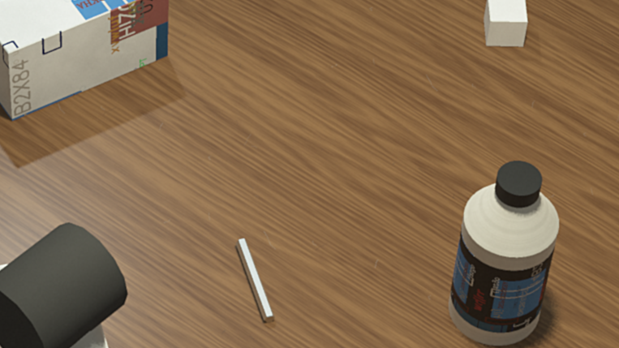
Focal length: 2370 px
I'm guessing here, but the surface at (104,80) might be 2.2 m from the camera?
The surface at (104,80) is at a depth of 1.78 m.
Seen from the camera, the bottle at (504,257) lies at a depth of 1.57 m.
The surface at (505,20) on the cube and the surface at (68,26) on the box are 0.34 m apart.
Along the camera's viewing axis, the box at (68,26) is 1.72 m out.
